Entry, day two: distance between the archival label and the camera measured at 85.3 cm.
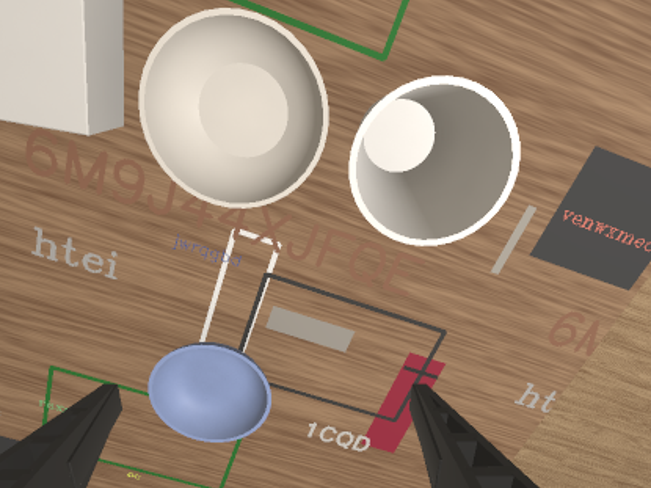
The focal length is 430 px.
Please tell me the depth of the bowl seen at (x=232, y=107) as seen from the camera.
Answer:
I'd say 26.2 cm.
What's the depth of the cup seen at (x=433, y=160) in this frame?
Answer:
That's 26.2 cm.
